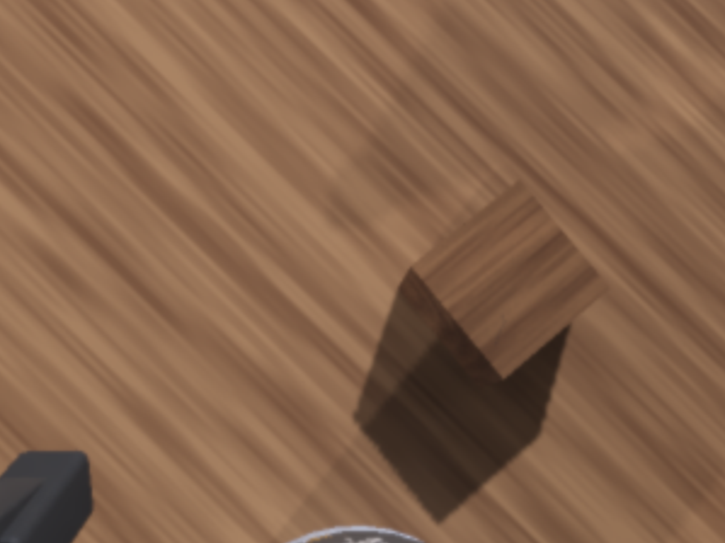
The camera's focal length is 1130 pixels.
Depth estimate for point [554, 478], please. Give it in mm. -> Approximately 206 mm.
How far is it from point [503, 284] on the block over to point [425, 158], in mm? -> About 38 mm apart.
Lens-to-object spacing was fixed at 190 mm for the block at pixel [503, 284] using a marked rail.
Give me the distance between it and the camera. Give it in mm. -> 190 mm.
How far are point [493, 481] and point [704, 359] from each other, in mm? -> 48 mm
